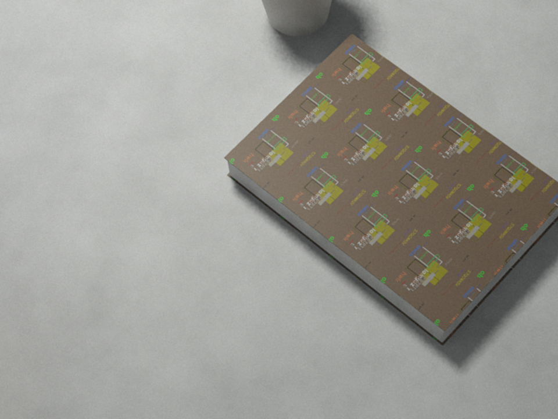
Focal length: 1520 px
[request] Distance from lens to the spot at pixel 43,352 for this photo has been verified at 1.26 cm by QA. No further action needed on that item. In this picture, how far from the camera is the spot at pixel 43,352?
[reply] It looks closer to 1.26 m, so I'd double-check that 1.26 cm.
